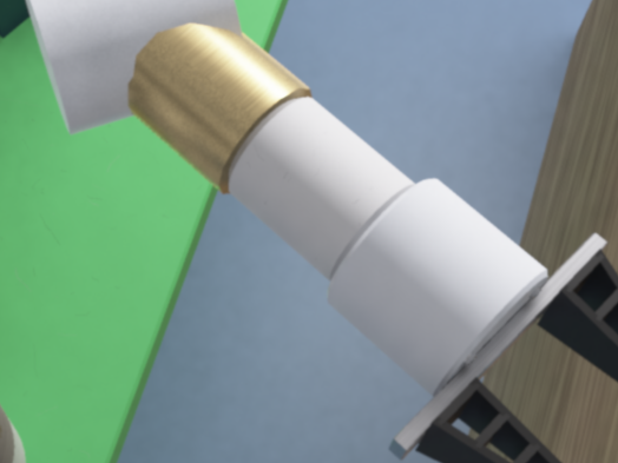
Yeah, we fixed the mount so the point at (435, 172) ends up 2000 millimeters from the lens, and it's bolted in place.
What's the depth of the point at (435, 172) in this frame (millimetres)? 2000
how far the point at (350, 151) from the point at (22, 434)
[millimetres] 459
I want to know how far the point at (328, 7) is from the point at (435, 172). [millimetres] 340
